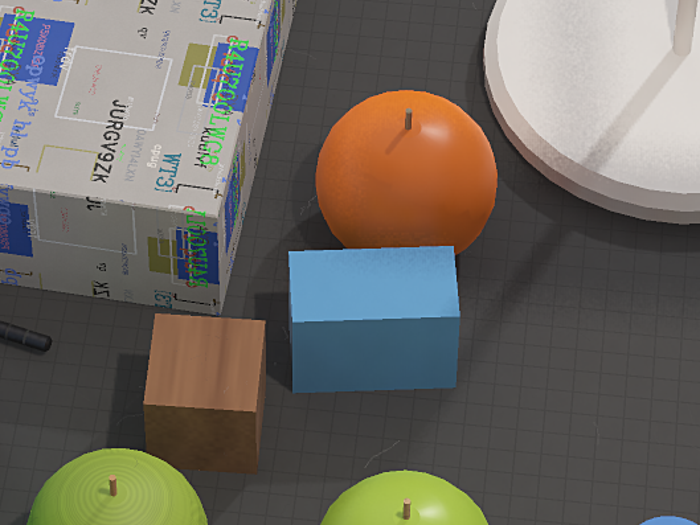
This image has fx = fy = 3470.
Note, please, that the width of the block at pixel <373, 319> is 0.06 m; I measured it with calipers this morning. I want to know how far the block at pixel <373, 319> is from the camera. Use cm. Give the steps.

Real size: about 6.0 cm (given)
Endpoints: (289, 322), (459, 316)
Apparent size = sqrt((459 - 289)^2 + (322 - 316)^2) = 170 px
Distance from the camera = focal length * real size / apparent size = 3470 * 6.0 / 170 = 122.5 cm
